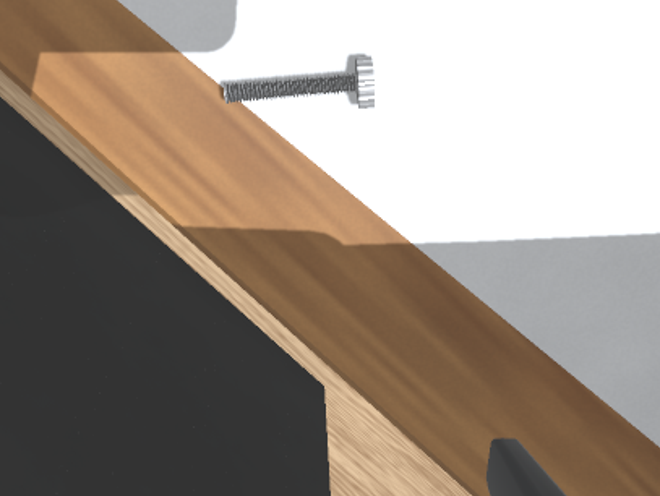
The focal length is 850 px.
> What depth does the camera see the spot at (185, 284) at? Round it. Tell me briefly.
Roughly 0.85 m.
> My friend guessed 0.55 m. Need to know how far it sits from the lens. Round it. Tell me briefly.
Depth: 0.85 m.
